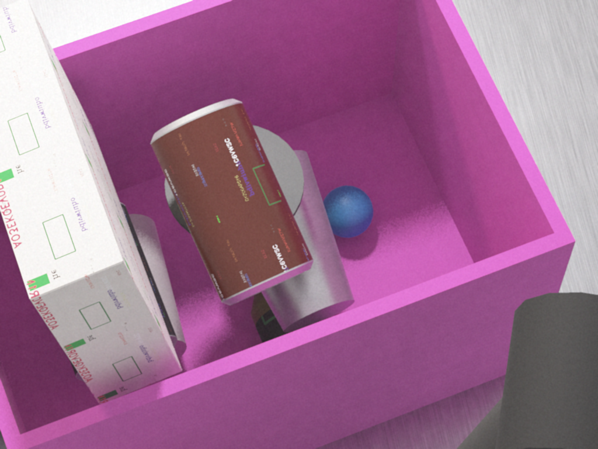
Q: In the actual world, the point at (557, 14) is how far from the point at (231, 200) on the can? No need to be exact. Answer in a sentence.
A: The segment joining the point at (231, 200) on the can and the point at (557, 14) has a length of 44 cm.
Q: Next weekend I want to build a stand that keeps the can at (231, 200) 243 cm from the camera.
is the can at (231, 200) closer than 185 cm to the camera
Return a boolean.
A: true
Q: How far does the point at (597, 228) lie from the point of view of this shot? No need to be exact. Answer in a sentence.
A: The distance between the lens and the point at (597, 228) is 142 cm.
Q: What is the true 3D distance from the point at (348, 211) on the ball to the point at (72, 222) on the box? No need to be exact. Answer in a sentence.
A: The Euclidean distance from the point at (348, 211) on the ball to the point at (72, 222) on the box measures 36 cm.
